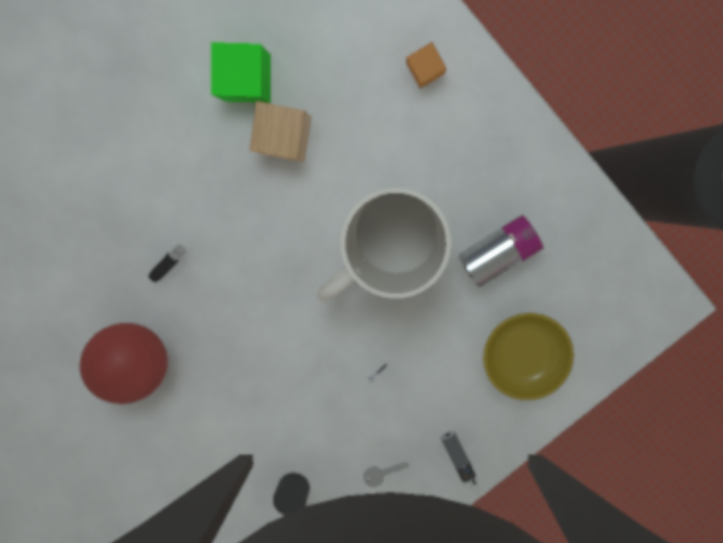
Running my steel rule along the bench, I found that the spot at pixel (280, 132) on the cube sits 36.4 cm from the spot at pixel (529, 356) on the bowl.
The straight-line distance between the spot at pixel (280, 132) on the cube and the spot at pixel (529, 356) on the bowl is 36.4 cm.
